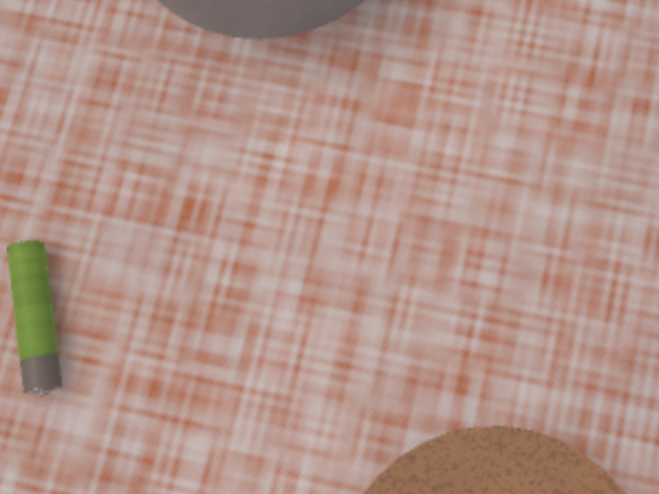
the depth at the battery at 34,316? That's 28.9cm.
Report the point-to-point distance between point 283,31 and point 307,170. approx 4.5cm
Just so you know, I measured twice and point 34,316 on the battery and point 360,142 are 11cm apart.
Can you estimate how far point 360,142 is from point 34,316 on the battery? 11cm
